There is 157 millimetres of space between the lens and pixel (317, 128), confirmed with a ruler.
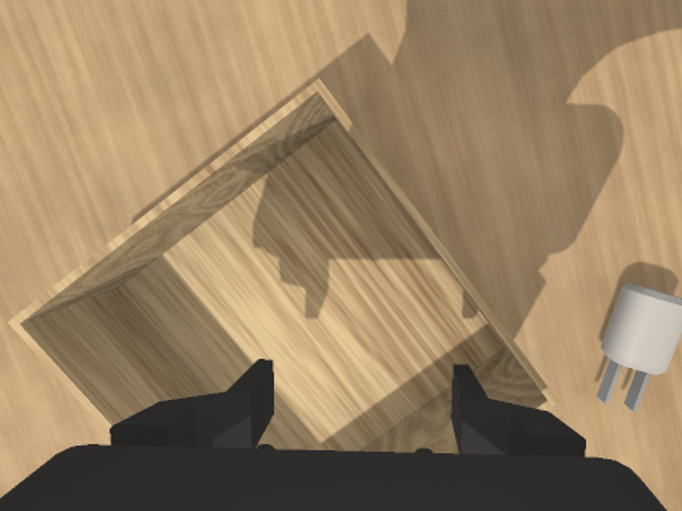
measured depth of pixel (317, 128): 157 millimetres
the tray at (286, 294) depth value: 178 millimetres
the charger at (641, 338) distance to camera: 148 millimetres
